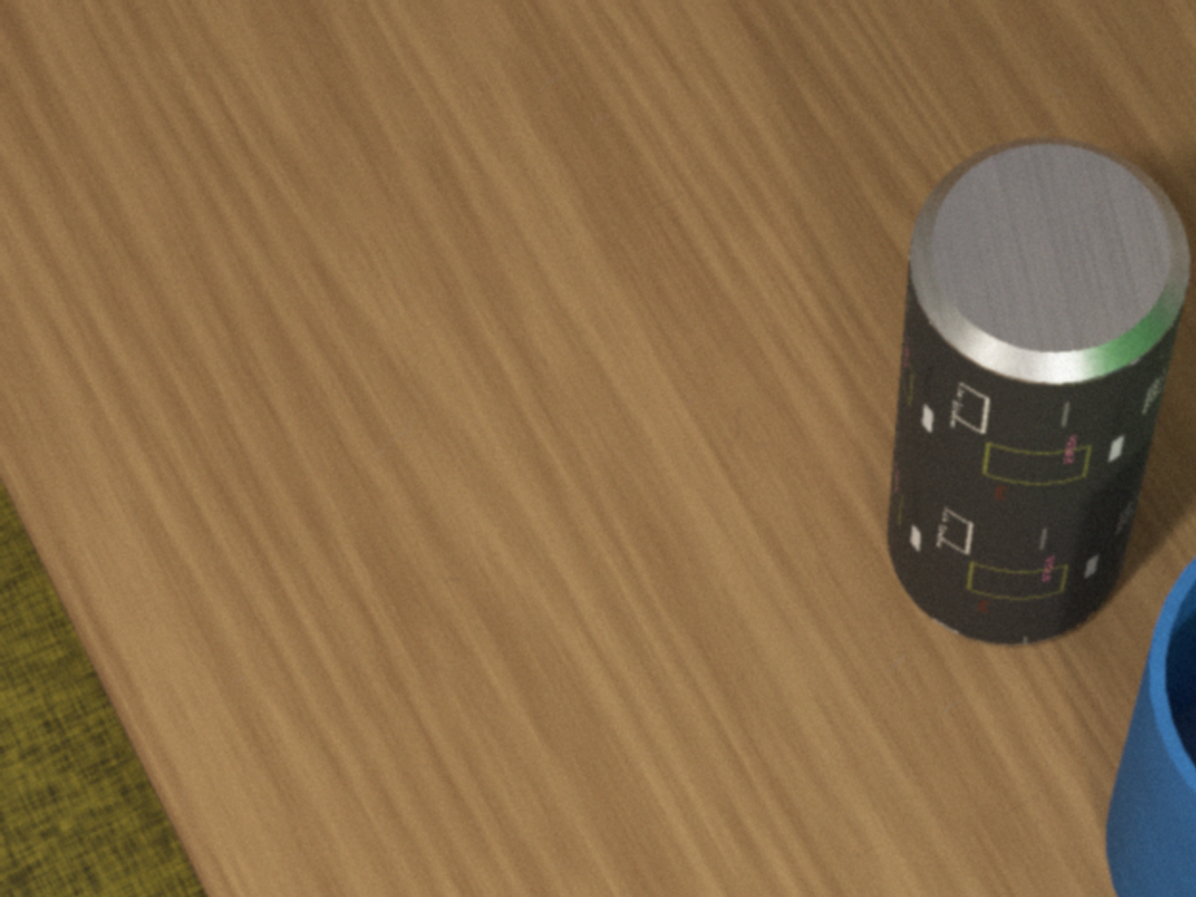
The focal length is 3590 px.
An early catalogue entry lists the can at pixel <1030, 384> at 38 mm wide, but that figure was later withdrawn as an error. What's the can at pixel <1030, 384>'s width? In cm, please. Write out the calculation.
Depth: about 70.4 cm
Endpoints: (902, 362), (1156, 420)
Size in the image = sqrt((1156 - 902)^2 + (420 - 362)^2) = 261 px
Physical size = depth * size in the image / focal length = 70.4 * 261 / 3590 = 5.1 cm
